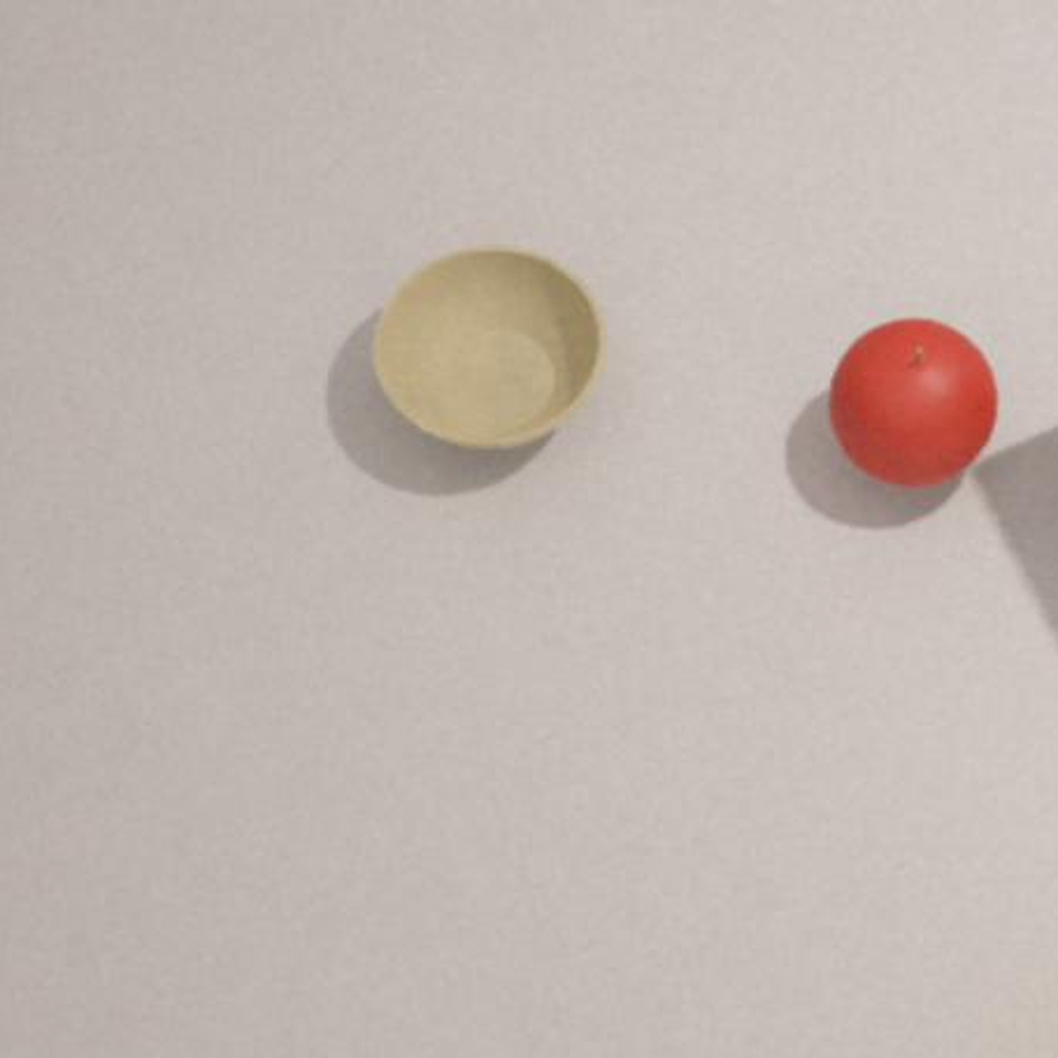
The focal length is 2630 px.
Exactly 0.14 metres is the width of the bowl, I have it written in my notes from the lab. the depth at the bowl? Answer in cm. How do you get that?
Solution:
True size ≈ 14.0 cm, as given
Edges: (375, 346), (605, 346)
Size in pixels = 605 - 375 = 230 px
Depth = focal length × true size / size in pixels = 2630 × 14.0 / 230 = 160.1 cm
